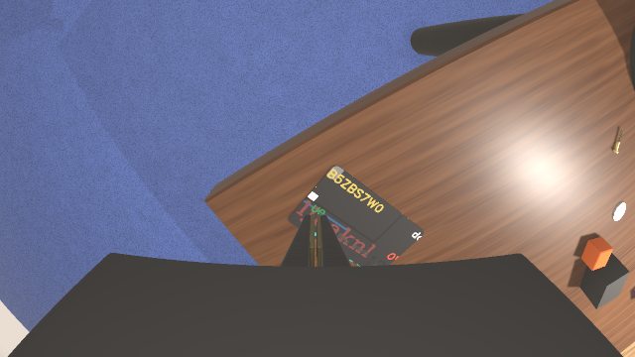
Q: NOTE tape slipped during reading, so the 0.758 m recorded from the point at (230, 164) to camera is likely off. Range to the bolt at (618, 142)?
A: 0.164 m
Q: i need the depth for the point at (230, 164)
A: 1.032 m
